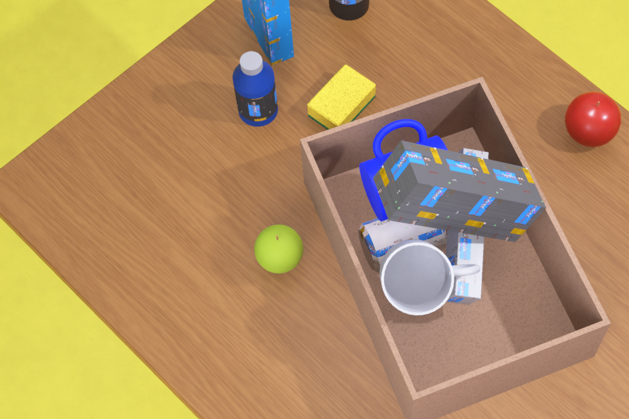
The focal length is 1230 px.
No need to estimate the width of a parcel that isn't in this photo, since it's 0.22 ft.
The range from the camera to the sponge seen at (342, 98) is 5.7 ft.
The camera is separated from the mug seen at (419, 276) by 5.1 ft.
